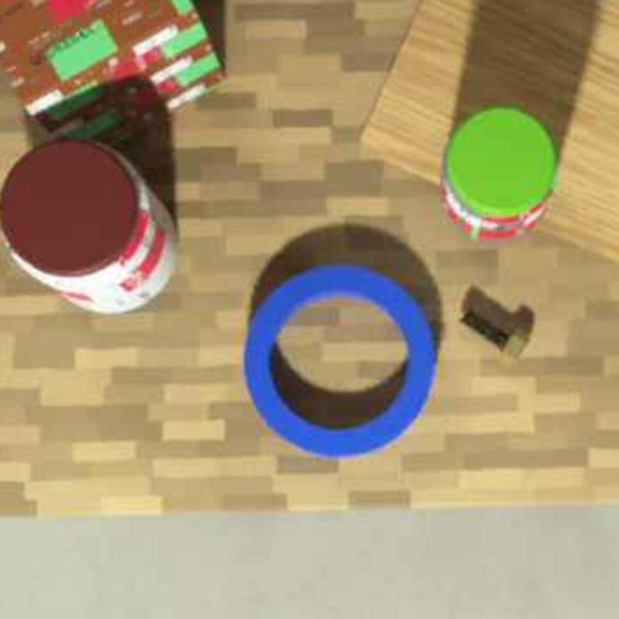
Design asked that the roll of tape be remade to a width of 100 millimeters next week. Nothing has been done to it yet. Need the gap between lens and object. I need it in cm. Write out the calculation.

True span ≈ 10.4 cm
Edge pixels: (271, 294), (406, 429)
Apparent span = √((406 − 271)² + (429 − 294)²) = 191 px
Focal length ≈ 2000 px
Distance from the camera = focal length × true span ÷ apparent span = 2000 × 10.4 ÷ 191 = 108.9 cm
